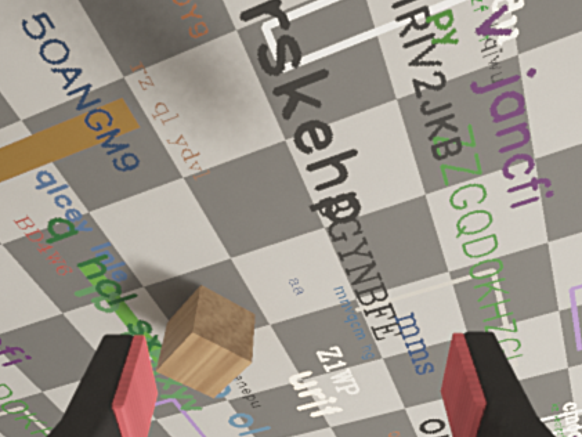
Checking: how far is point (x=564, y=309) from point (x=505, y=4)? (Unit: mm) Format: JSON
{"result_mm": 109}

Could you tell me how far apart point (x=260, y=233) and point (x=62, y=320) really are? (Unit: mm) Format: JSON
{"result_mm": 79}

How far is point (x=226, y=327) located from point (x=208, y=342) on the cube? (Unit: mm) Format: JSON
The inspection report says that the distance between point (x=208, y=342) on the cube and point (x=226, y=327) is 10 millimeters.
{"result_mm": 10}

